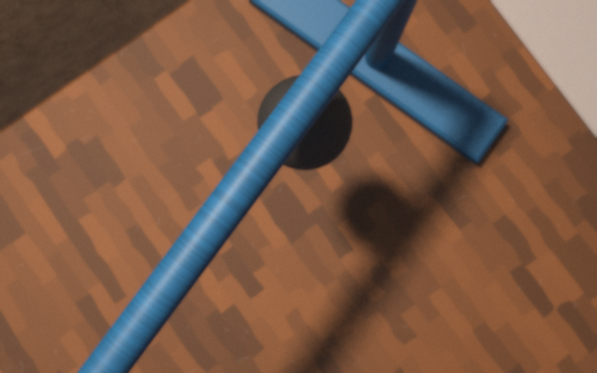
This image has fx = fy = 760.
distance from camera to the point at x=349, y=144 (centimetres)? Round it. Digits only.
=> 43
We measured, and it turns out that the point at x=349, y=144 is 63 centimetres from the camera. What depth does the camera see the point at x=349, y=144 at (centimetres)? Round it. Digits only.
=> 63
